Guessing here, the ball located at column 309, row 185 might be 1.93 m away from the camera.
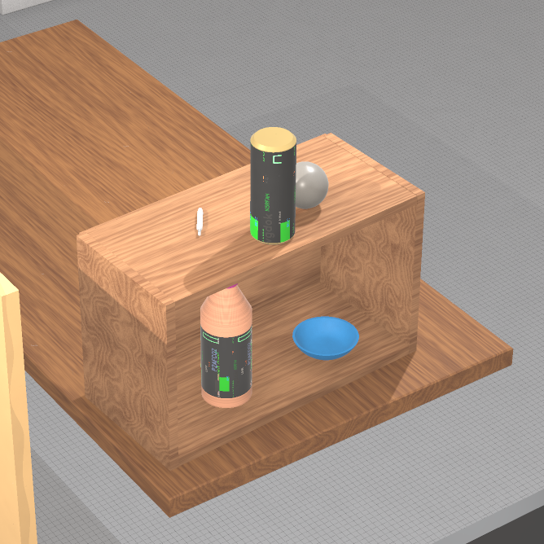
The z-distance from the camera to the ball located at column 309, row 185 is 2.44 m.
